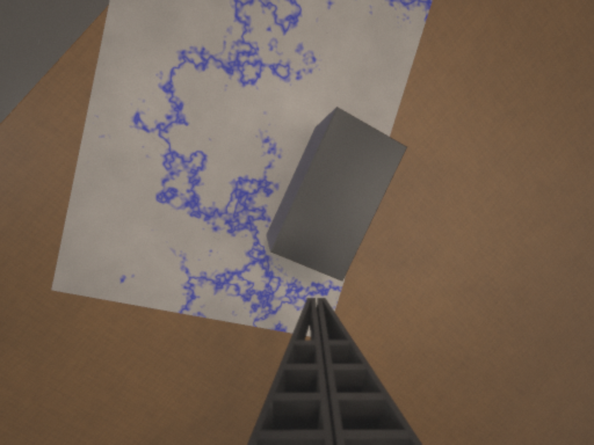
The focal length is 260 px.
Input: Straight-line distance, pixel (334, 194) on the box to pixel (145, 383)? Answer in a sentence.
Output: They're about 207 mm apart.
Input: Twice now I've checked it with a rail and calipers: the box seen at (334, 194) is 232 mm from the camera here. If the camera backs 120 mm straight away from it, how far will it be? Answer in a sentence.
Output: Going by the figure you gave, it's 352 mm.
